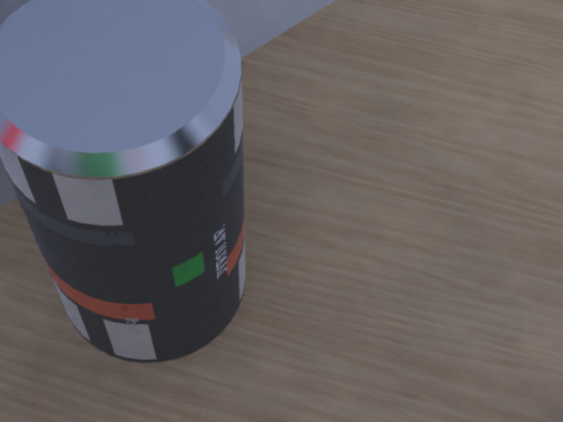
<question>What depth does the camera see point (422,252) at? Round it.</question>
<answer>about 33 centimeters</answer>
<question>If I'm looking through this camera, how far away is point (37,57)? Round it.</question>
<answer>about 21 centimeters</answer>
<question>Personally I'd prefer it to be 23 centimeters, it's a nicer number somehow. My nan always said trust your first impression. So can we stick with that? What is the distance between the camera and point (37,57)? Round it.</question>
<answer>about 21 centimeters</answer>
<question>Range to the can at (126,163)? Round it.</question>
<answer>about 20 centimeters</answer>
